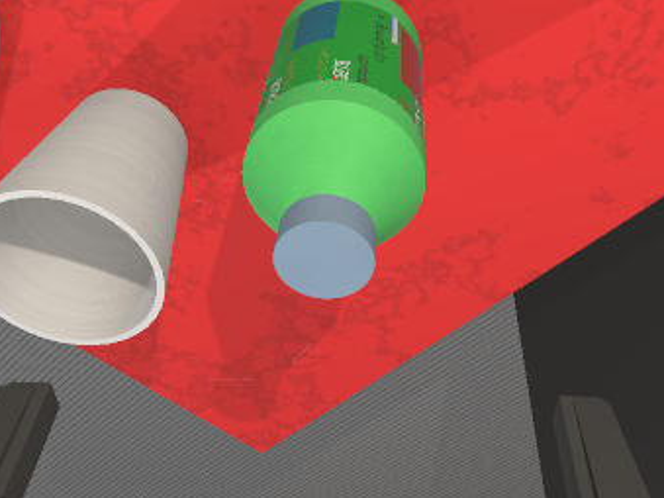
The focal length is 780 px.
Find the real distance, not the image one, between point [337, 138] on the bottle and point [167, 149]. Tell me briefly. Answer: approx 12.1 cm
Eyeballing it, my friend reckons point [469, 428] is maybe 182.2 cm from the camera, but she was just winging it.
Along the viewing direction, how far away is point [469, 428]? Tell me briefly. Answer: Somewhere near 184 cm.
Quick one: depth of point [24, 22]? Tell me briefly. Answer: Around 33.4 cm.
